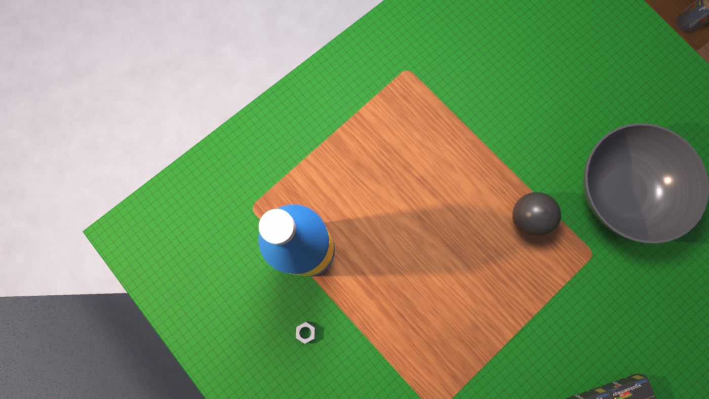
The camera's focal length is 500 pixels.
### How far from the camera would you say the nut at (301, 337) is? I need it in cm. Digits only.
69.7

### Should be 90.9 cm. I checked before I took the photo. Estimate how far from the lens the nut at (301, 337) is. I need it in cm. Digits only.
90.9

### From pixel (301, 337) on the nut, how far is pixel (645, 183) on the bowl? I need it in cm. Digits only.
72.4

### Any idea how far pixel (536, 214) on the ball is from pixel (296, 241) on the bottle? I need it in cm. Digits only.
47.2

